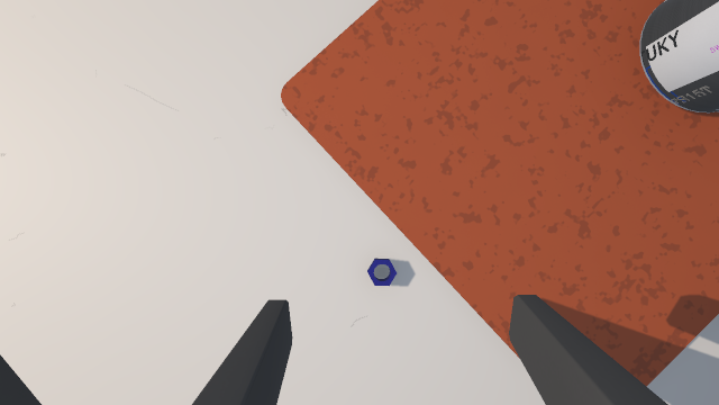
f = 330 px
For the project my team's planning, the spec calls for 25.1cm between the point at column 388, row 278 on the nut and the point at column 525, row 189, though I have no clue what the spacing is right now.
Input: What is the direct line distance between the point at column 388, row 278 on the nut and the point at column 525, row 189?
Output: Estimated: 8.5cm.
